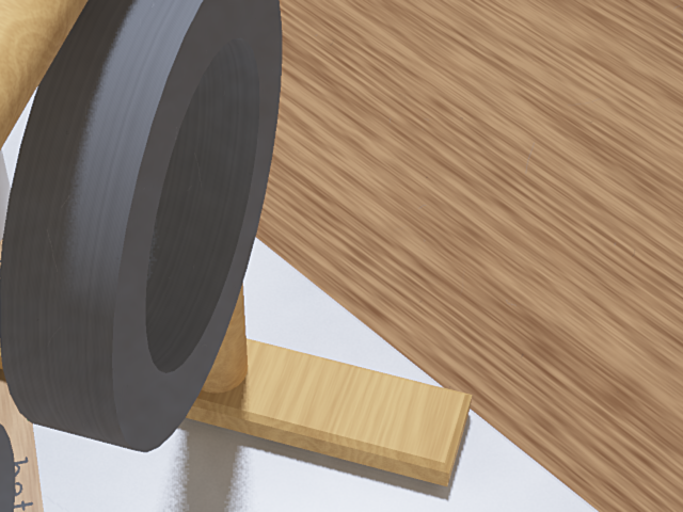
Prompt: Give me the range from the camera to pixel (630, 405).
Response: 1313 millimeters

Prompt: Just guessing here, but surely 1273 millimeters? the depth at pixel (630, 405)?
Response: 1313 millimeters

